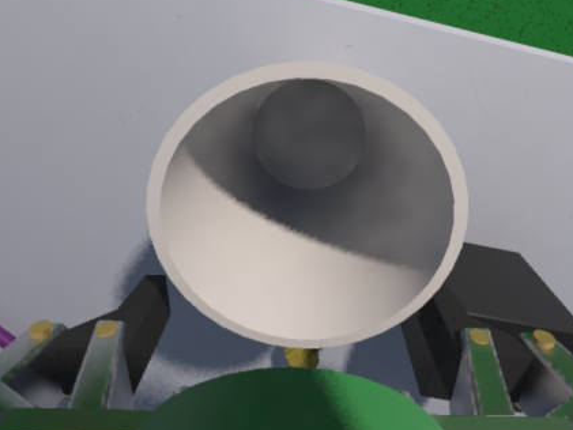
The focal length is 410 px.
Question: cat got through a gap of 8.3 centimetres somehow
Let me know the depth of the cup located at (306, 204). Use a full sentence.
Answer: Relative to the camera, the cup located at (306, 204) sits at a depth of 15.9 centimetres.

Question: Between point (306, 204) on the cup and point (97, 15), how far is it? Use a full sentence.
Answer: Measured in 3D, the distance from point (306, 204) on the cup to point (97, 15) is 10.2 centimetres.

